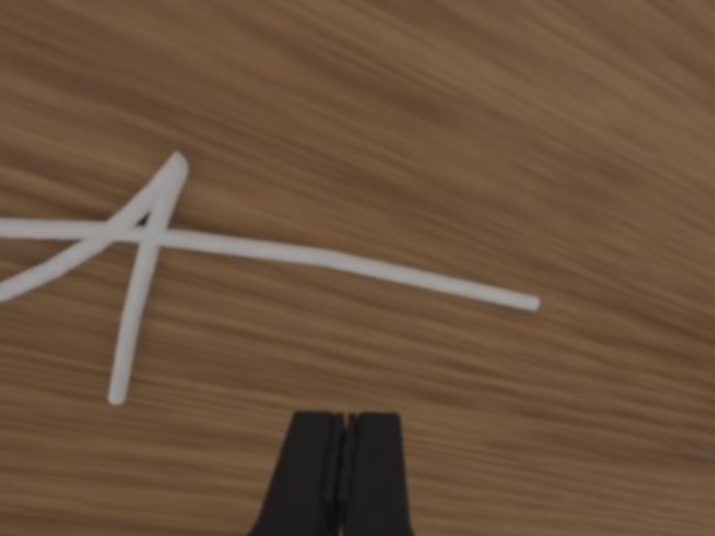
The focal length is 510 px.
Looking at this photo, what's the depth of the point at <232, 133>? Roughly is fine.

12 cm

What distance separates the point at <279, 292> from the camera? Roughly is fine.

14 cm

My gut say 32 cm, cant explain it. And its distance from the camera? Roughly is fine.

14 cm

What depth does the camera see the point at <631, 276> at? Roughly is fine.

15 cm

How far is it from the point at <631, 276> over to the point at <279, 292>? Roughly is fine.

11 cm

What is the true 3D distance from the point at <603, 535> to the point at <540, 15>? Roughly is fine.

24 cm

